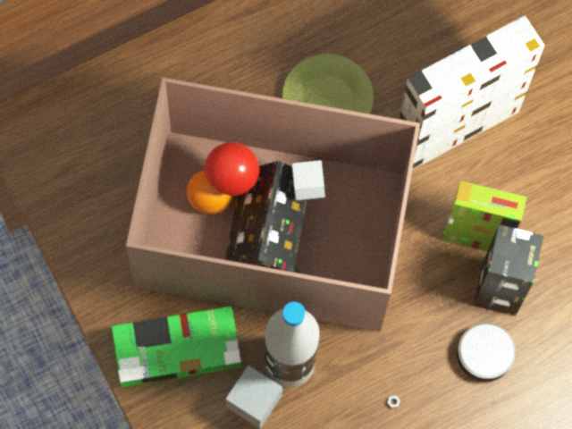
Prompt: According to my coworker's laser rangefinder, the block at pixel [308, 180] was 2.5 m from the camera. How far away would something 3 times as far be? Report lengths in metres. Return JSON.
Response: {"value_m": 7.5}

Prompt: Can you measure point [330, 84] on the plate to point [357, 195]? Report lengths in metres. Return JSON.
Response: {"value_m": 0.17}

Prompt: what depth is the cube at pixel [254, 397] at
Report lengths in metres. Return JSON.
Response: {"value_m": 2.48}

